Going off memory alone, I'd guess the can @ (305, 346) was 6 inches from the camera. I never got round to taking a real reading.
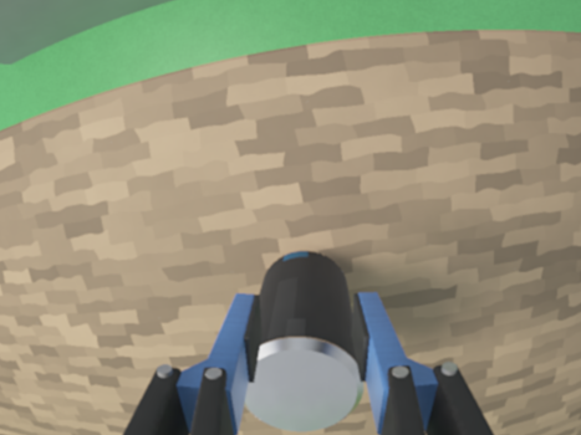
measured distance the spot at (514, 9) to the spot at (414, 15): 12 inches
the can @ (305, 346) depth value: 7 inches
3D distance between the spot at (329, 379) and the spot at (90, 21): 43 inches
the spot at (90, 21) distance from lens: 33 inches
